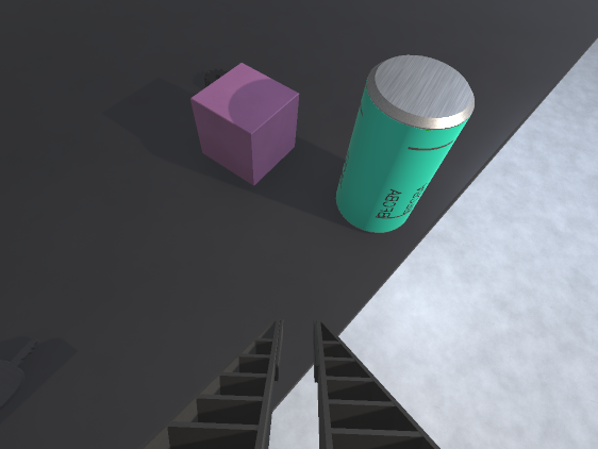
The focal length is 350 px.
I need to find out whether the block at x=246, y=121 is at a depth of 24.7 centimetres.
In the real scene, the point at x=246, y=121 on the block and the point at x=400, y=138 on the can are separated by 12.1 centimetres, point to point.
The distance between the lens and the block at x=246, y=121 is 27.2 centimetres.
